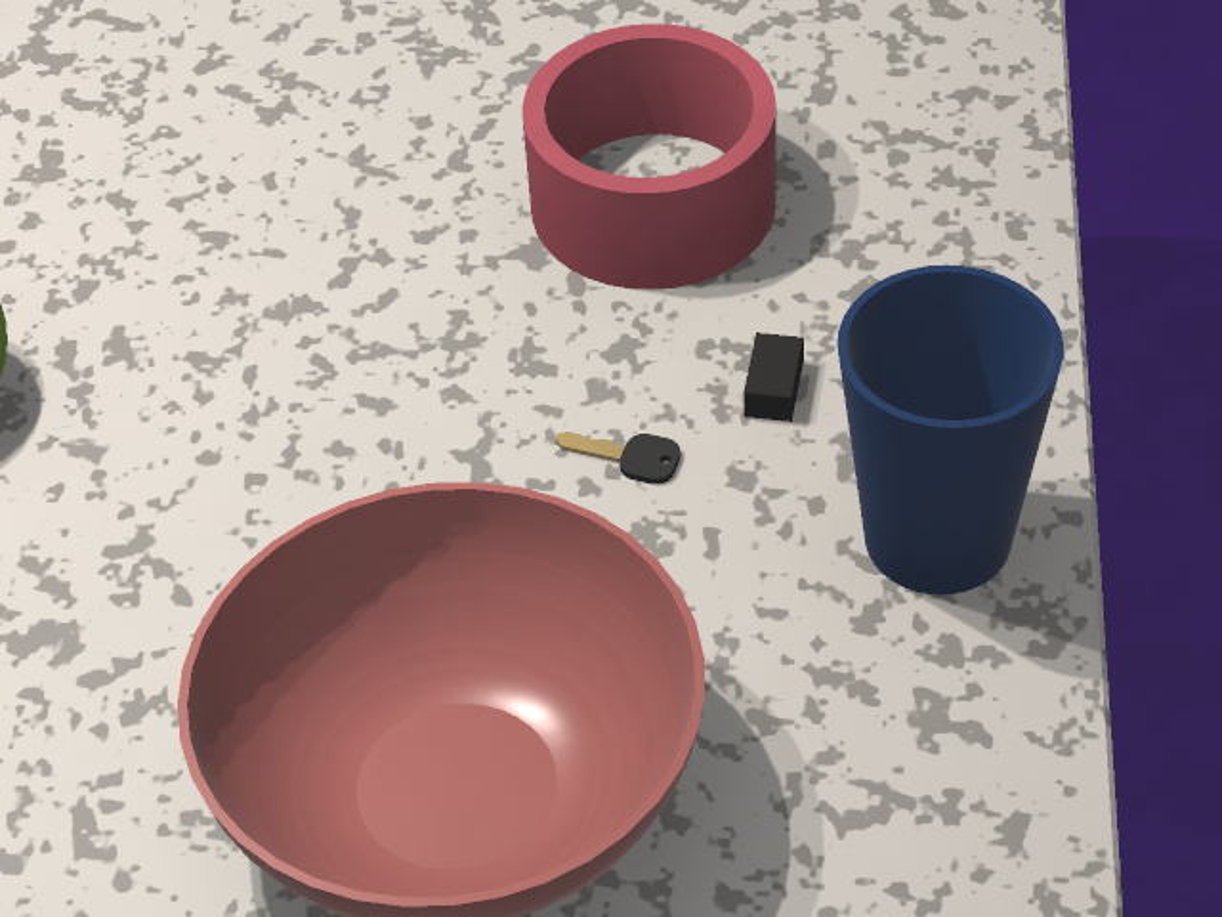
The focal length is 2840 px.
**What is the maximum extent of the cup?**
Approximately 4.2 in

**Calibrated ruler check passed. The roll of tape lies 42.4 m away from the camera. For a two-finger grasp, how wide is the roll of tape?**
Approximately 3.5 in

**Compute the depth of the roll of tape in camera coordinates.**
Roughly 42.4 in. The 42.4 m figure must have the wrong number or unit.

